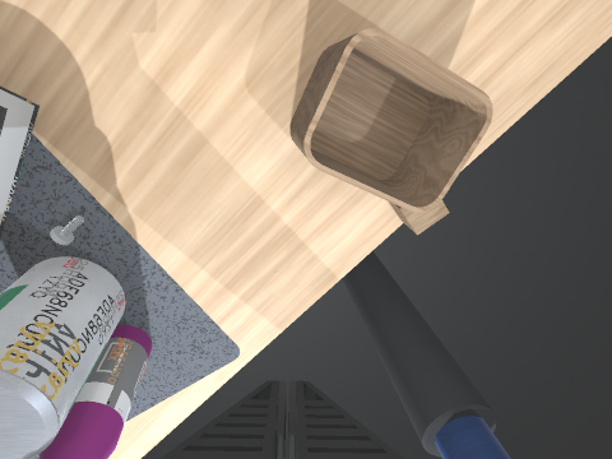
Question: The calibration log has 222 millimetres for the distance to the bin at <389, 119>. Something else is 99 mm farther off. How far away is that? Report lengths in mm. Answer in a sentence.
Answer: Going by the figure you gave, it's 321 mm.

